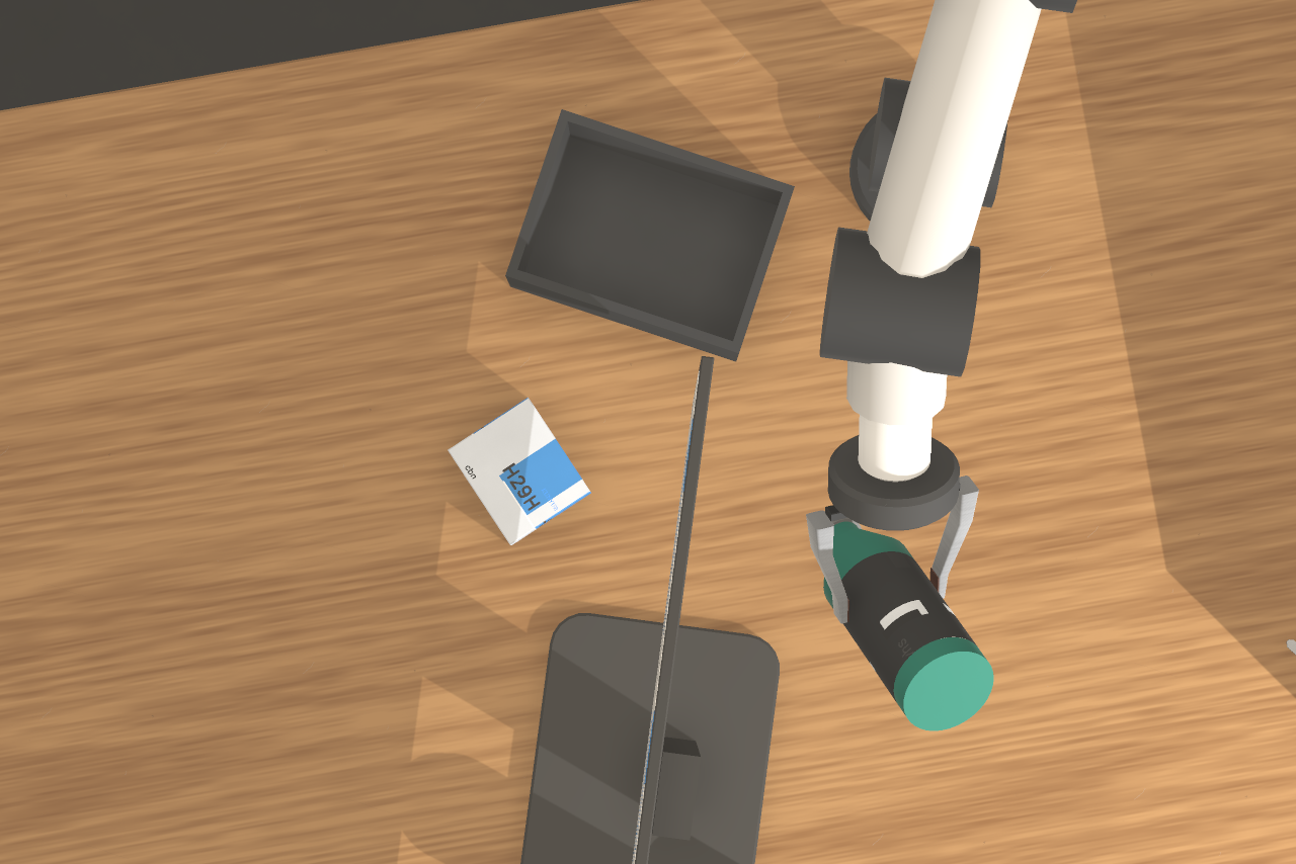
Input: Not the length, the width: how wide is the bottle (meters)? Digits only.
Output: 0.06
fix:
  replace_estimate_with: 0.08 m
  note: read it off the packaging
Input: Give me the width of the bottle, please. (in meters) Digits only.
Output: 0.08
